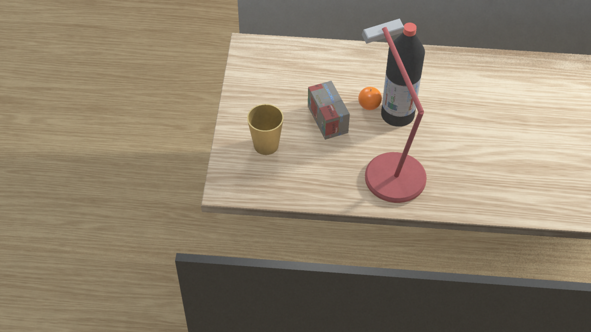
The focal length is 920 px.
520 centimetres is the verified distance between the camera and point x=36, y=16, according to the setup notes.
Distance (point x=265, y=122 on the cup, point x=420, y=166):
55 centimetres
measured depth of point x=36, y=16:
520 centimetres
